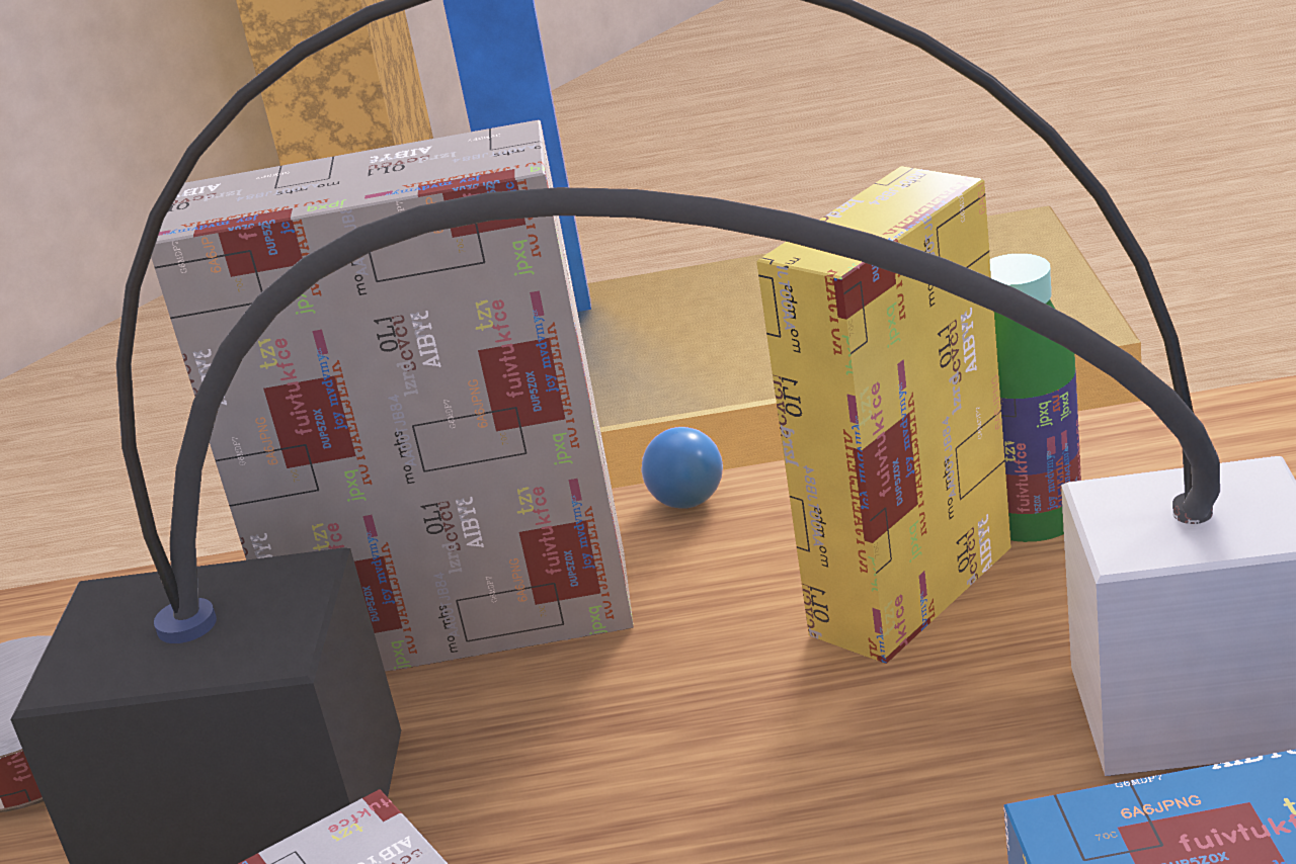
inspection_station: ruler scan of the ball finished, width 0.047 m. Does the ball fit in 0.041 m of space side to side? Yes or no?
no
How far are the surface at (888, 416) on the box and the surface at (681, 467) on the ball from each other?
0.21 m
